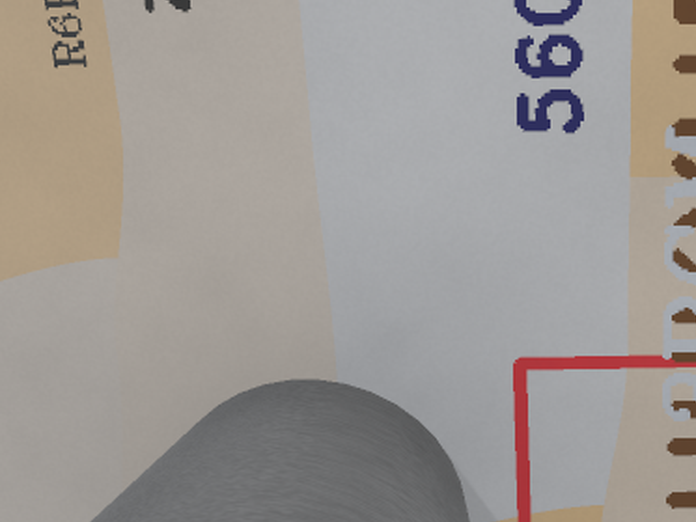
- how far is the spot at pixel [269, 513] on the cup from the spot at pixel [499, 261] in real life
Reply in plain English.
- A string stretched from the spot at pixel [269, 513] on the cup to the spot at pixel [499, 261] would measure 7 centimeters.
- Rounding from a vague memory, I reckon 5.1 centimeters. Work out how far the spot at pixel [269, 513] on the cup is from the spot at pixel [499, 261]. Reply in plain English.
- The straight-line distance between the spot at pixel [269, 513] on the cup and the spot at pixel [499, 261] is 7 centimeters.
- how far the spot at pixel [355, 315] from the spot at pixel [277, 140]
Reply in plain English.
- A string stretched from the spot at pixel [355, 315] to the spot at pixel [277, 140] would measure 3.5 centimeters.
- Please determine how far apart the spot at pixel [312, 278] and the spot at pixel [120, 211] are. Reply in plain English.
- From the spot at pixel [312, 278] to the spot at pixel [120, 211] it is 3.6 centimeters.
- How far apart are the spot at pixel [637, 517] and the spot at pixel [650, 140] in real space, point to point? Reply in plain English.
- The direct distance between the spot at pixel [637, 517] and the spot at pixel [650, 140] works out to 7.4 centimeters.
